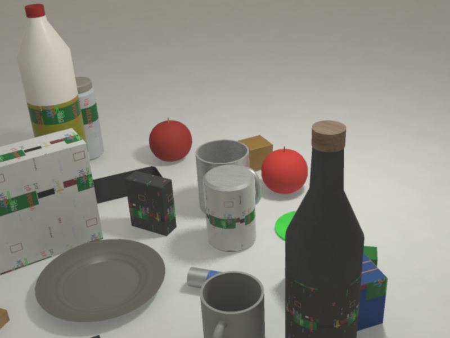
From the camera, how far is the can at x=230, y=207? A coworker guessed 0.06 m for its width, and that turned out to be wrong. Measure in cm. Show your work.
Real size: about 7.1 cm
Edges: (205, 208), (255, 207)
Size in pixels = sqrt((255 - 205)^2 + (208 - 207)^2) = 50 px
Focal length: about 590 px
Depth = focal length * real size / size in pixels = 590 * 7.1 / 50 = 83.8 cm
